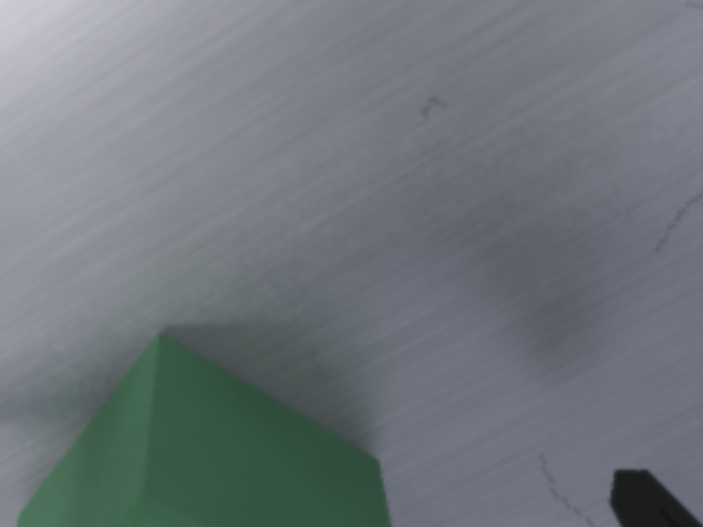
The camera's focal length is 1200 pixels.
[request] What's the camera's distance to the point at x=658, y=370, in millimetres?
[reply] 172mm
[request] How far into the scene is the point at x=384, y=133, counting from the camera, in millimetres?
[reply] 152mm
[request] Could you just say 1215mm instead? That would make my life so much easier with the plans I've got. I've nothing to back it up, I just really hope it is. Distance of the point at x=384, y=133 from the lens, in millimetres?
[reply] 152mm
